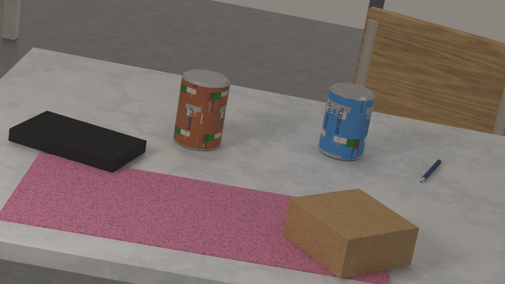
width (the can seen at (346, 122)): 0.07 metres
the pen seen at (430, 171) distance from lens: 1.85 metres
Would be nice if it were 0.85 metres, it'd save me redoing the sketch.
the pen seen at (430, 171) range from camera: 1.85 metres
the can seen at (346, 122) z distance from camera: 1.81 metres
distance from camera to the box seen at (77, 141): 1.66 metres
